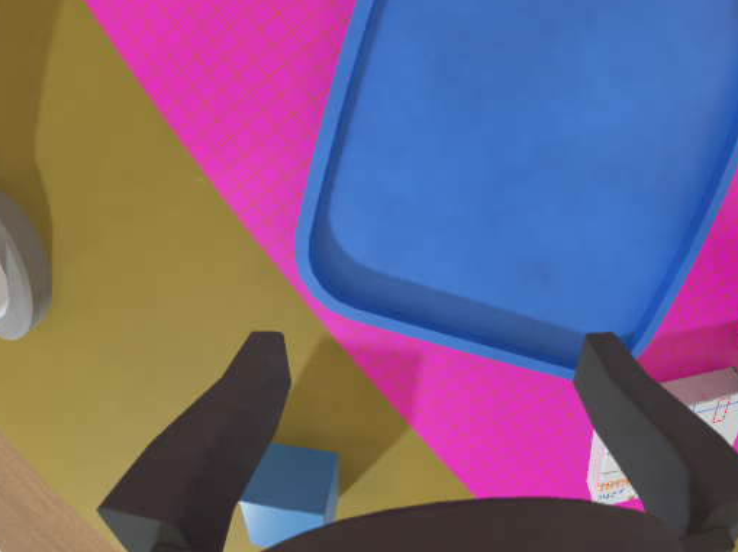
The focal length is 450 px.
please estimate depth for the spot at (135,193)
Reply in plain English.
The spot at (135,193) is at a depth of 187 mm.
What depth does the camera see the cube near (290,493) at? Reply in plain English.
The camera is separated from the cube near (290,493) by 208 mm.
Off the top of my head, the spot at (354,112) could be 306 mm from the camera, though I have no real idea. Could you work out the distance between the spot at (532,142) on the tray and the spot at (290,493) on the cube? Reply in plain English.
A straight line from the spot at (532,142) on the tray to the spot at (290,493) on the cube would be 198 mm long.
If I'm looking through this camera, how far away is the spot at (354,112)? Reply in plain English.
The camera sees the spot at (354,112) at a depth of 159 mm.
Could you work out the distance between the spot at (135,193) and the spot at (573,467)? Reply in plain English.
In the real scene, the spot at (135,193) and the spot at (573,467) are separated by 274 mm, point to point.
